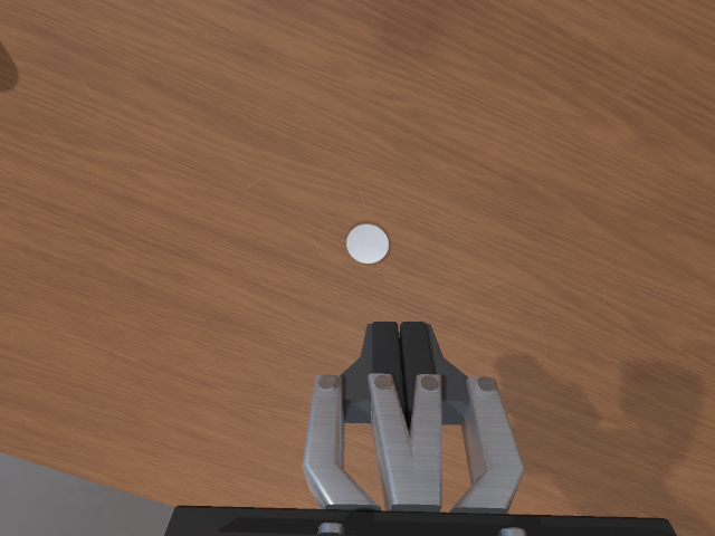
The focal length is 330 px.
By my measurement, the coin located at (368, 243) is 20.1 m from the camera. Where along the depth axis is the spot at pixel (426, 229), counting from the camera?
roughly 19.5cm
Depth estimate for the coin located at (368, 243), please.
Roughly 20.1cm. The 20.1 m figure must have the wrong number or unit.
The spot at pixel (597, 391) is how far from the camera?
roughly 23.7cm
